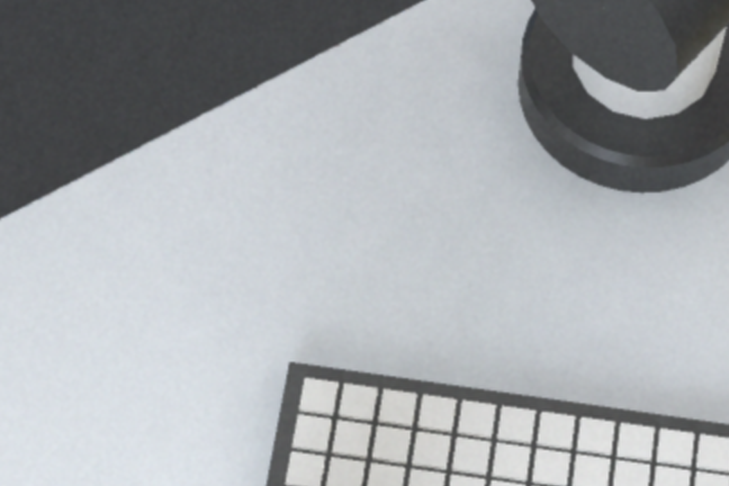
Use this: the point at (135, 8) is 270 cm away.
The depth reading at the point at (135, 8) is 270 cm.
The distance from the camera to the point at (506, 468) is 151 cm.
